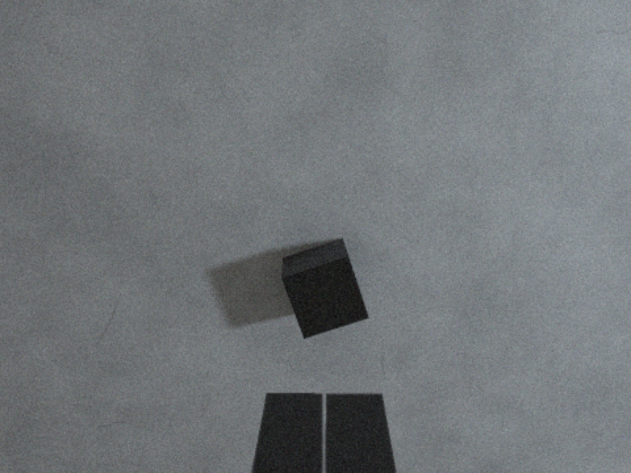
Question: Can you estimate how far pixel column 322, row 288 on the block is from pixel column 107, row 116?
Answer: 0.14 meters.

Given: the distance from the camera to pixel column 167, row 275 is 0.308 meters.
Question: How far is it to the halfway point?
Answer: 0.154 meters.

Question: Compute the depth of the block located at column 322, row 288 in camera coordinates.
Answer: 0.276 meters.

